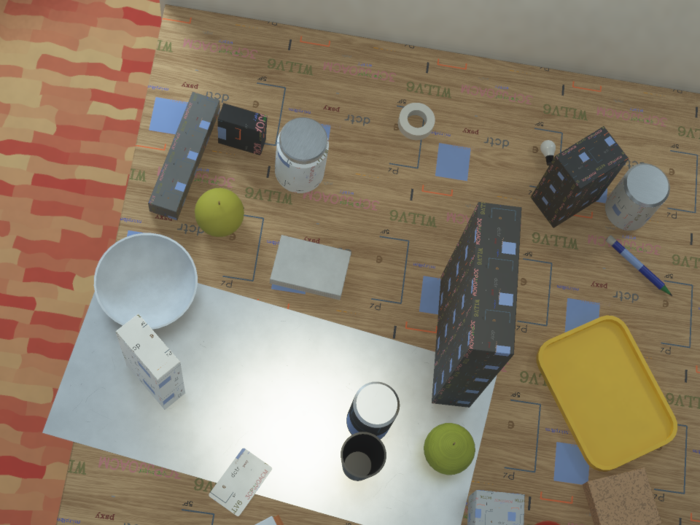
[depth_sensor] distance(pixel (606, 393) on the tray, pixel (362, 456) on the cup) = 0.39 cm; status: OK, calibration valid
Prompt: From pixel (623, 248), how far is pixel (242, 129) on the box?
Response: It comes to 0.63 meters.

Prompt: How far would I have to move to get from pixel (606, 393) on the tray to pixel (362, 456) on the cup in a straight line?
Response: I think there's been a mix-up: it looks like 0.39 meters, not 0.39 cm.

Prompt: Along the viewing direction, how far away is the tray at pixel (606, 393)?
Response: That's 1.89 meters.

